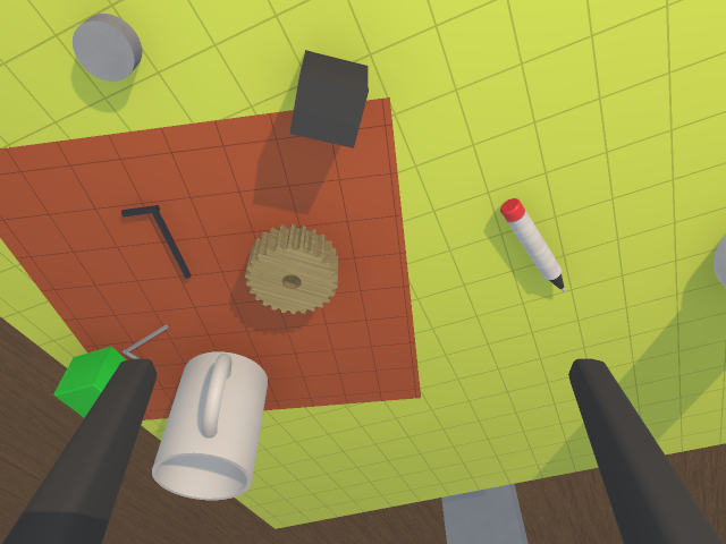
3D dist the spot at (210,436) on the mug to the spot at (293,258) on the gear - 134 millimeters
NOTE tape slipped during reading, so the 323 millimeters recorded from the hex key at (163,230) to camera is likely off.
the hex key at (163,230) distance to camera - 314 millimeters
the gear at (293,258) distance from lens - 306 millimeters
